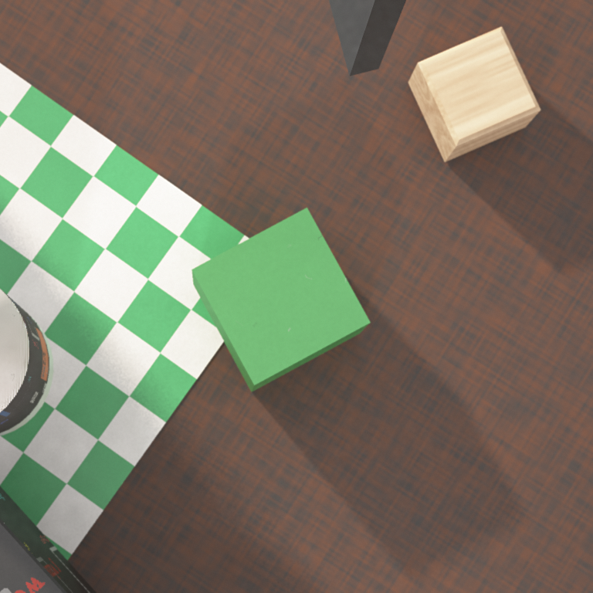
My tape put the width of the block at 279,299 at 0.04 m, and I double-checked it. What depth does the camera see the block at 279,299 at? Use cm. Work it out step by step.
Real size = 4.0 cm (your figure)
Edge pixels: (219, 331), (339, 267)
Size in the image = √((339 − 219)² + (331 − 267)²) = 136 px
Focal length ≈ 1690 px
Distance from the camera = focal length × real size ÷ size in the image = 1690 × 4.0 ÷ 136 = 49.7 cm
